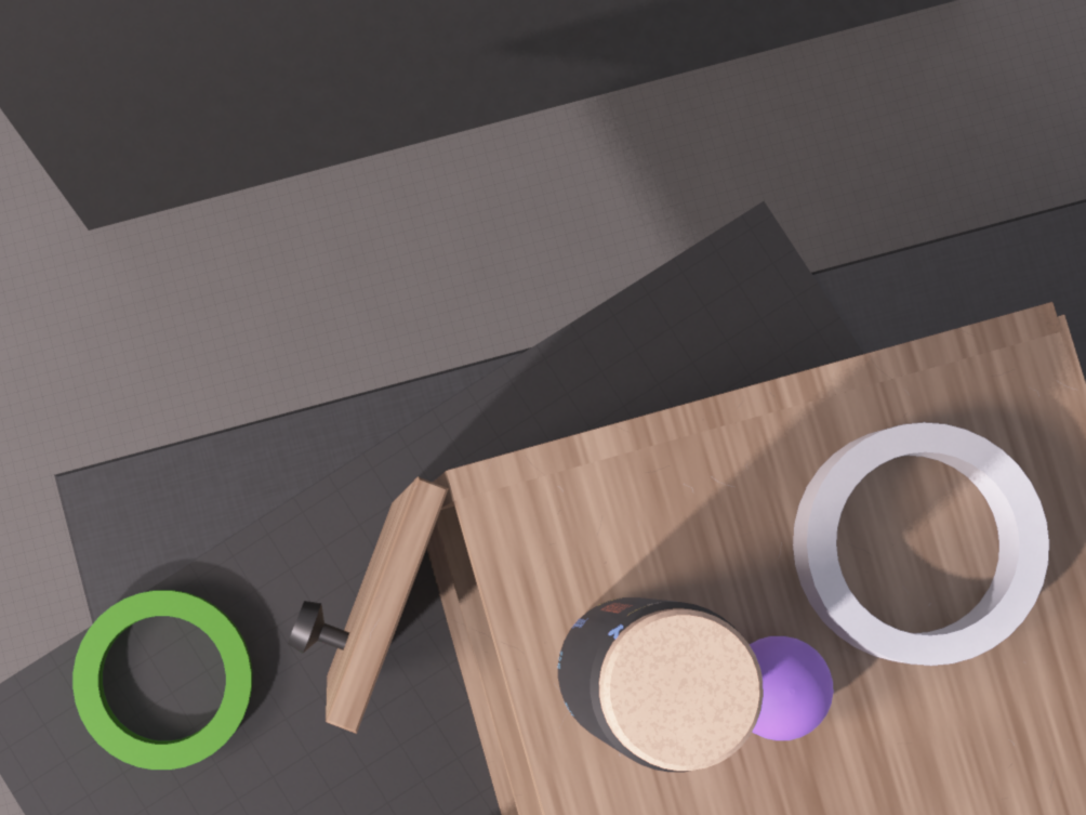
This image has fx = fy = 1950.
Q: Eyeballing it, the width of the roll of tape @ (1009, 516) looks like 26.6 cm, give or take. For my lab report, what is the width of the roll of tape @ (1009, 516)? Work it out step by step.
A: Distance from the camera ~ 81.2 cm
Endpoints: (794, 535), (1047, 552)
Apparent span = sqrt((1047 - 794)**2 + (552 - 535)**2) = 254 px
Actual span = distance from the camera * apparent span / focal length = 81.2 * 254 / 1950 = 10.6 cm
